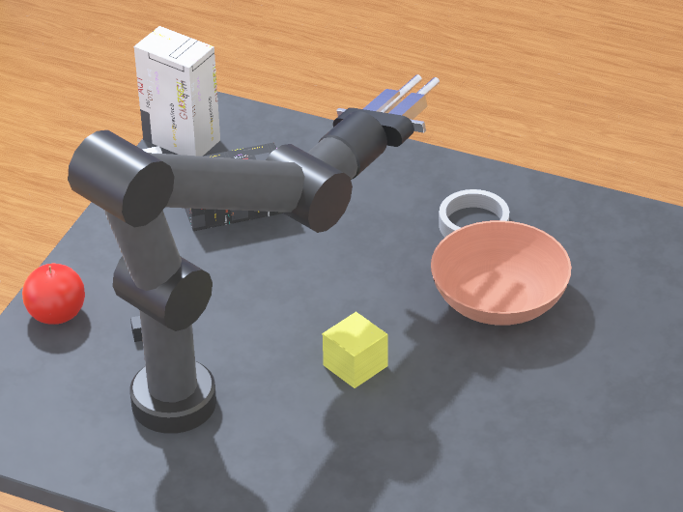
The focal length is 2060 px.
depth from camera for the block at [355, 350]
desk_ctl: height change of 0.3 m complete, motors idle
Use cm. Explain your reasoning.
Actual size ~ 8.6 cm
Opposite edges: (328, 368), (383, 330)
Size in the image = sqrt((383 - 328)**2 + (368 - 330)**2) = 67 px
Depth = focal length * actual size / size in the image = 2060 * 8.6 / 67 = 264.4 cm
